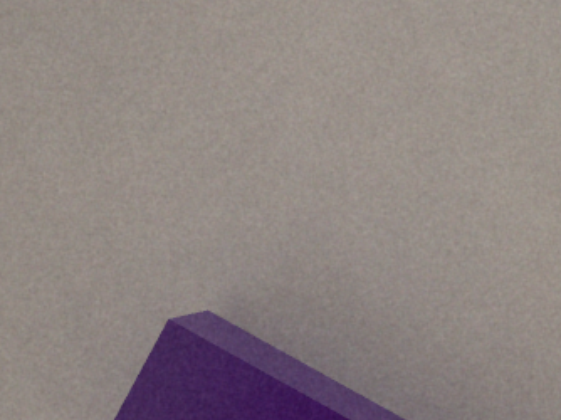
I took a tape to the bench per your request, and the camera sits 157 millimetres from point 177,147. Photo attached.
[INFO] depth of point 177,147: 157 millimetres
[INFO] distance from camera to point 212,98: 156 millimetres
